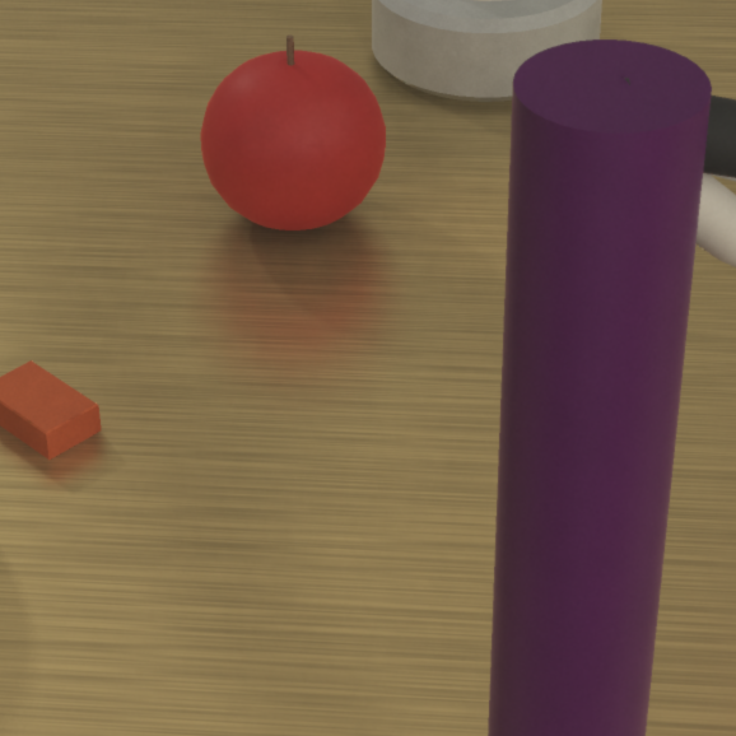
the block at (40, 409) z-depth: 62.2 cm
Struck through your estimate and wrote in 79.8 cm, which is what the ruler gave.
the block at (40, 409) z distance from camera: 79.8 cm
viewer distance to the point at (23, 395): 80.5 cm
